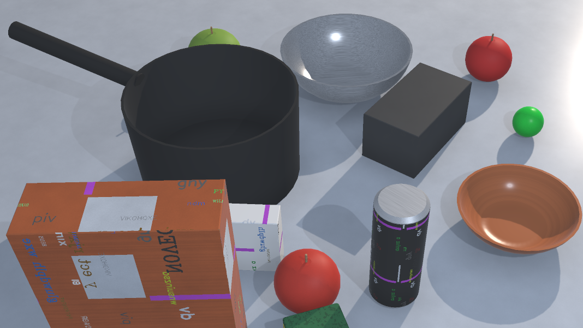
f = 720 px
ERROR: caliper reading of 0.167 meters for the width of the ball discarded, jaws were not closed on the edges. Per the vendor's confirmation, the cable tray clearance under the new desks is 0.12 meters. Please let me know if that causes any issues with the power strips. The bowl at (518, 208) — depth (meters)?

0.841 meters or so.

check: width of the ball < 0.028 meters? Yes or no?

no

